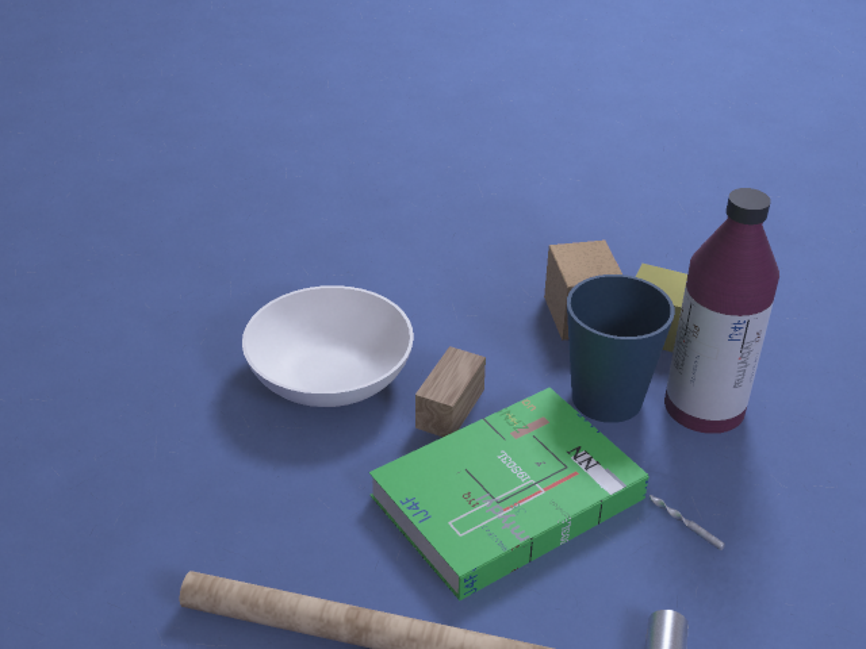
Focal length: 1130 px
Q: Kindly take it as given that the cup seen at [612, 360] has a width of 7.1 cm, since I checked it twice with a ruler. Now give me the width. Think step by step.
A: Physical span ≈ 7.1 cm (your figure)
Answer: 7.1 cm
